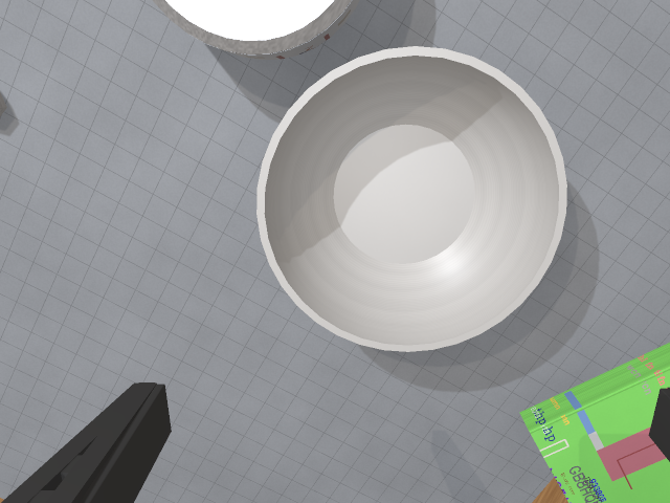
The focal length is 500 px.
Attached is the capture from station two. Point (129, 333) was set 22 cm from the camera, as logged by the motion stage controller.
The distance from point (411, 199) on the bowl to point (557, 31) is 8 cm.
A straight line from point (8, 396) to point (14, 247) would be 7 cm long.
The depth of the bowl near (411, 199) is 19 cm.
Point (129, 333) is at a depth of 22 cm.
